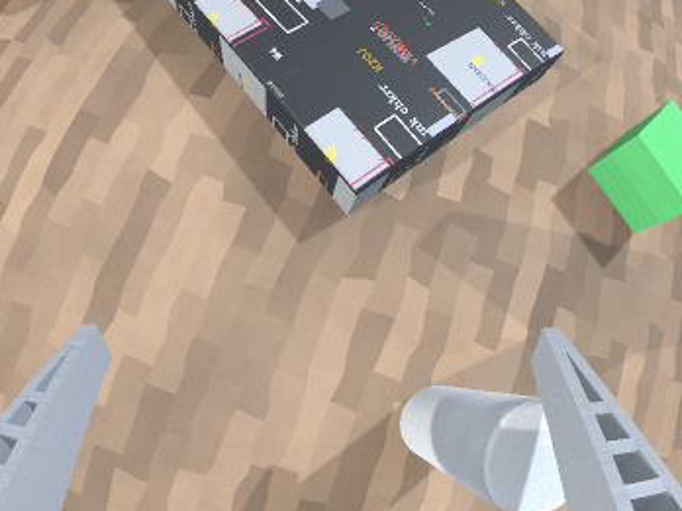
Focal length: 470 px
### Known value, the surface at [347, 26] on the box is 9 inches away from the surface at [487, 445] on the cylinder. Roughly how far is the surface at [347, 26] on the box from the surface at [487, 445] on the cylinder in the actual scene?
A straight line from the surface at [347, 26] on the box to the surface at [487, 445] on the cylinder would be 9 inches long.

